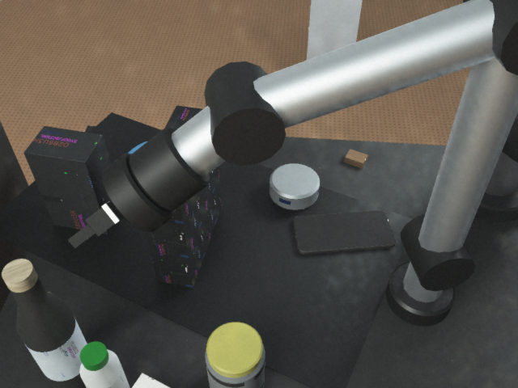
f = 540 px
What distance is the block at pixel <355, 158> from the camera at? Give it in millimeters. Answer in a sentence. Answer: The block at pixel <355, 158> has a depth from the camera of 982 mm.
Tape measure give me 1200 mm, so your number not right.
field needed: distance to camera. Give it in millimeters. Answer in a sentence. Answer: The camera is separated from the block at pixel <355, 158> by 1200 mm.
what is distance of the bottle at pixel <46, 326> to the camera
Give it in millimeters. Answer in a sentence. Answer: The distance between the lens and the bottle at pixel <46, 326> is 720 mm.
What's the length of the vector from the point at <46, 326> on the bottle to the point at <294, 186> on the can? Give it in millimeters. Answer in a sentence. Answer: The straight-line distance between the point at <46, 326> on the bottle and the point at <294, 186> on the can is 555 mm.
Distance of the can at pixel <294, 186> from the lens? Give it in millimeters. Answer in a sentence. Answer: In camera coordinates, the can at pixel <294, 186> has a depth of 1102 mm.
